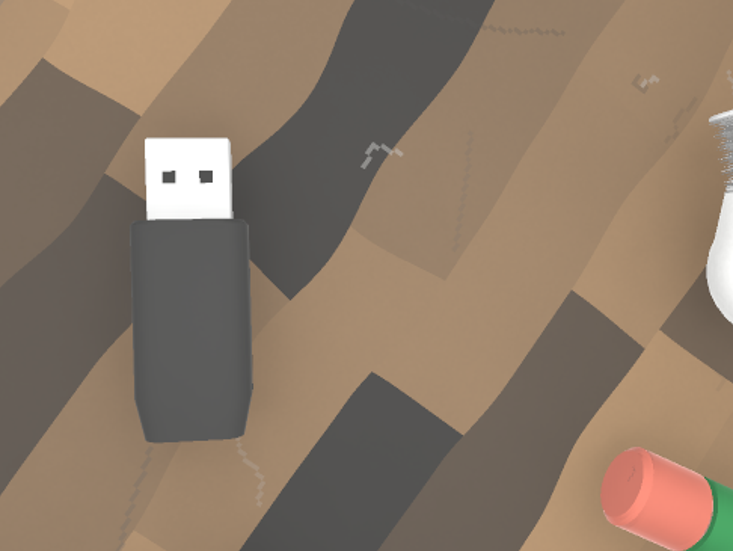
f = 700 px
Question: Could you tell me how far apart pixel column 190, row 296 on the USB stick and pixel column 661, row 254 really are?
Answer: Close to 77mm.

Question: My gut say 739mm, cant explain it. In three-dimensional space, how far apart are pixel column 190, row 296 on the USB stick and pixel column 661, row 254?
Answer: Somewhere around 77mm.

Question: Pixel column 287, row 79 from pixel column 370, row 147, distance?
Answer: That's roughly 17mm.

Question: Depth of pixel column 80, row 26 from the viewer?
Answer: Approximately 106mm.

